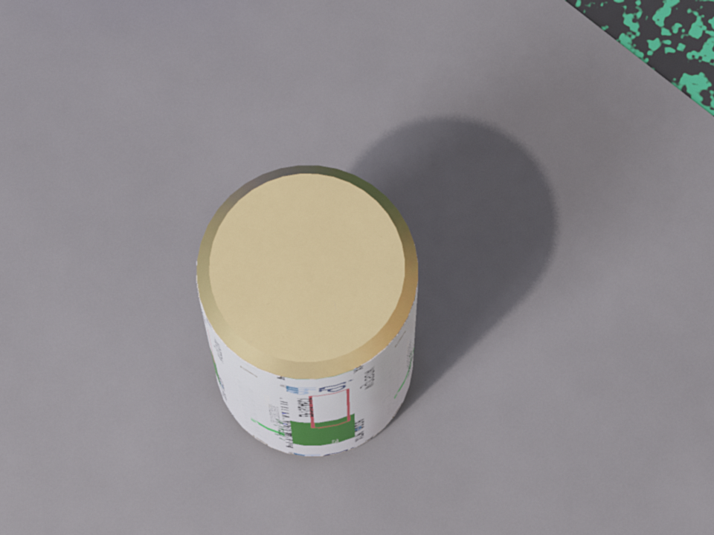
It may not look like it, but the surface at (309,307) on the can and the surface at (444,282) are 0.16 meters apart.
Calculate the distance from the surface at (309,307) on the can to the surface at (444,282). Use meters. 0.16
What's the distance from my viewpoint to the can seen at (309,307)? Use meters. 1.012
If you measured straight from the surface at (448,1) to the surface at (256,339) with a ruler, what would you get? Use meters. 0.241
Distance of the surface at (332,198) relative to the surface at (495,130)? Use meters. 0.173
